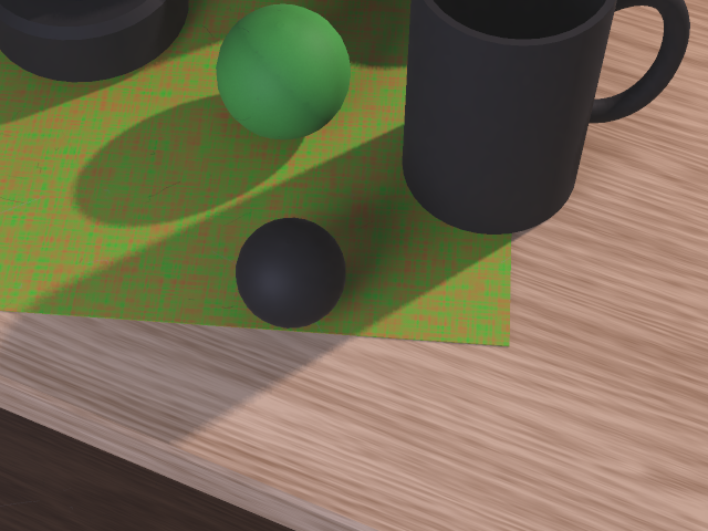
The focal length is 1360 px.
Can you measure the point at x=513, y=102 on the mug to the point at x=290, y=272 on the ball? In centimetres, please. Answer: 10.3
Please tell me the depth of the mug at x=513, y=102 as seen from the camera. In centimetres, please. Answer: 49.5
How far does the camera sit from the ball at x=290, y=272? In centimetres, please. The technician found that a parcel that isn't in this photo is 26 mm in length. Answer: 50.7
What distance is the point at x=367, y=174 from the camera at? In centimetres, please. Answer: 58.2
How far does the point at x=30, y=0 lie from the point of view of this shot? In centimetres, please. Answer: 59
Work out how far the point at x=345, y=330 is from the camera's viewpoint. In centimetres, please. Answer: 53.9
